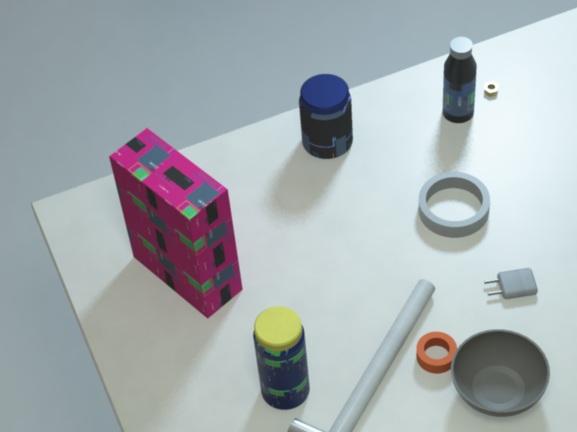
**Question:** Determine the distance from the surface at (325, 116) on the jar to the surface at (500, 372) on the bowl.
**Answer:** About 0.43 m.

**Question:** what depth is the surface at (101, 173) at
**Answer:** About 3.11 m.

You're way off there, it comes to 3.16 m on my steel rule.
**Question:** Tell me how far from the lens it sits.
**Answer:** 3.16 m.

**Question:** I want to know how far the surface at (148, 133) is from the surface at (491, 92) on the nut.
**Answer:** About 0.56 m.

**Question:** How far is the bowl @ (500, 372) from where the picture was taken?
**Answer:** About 1.85 m.

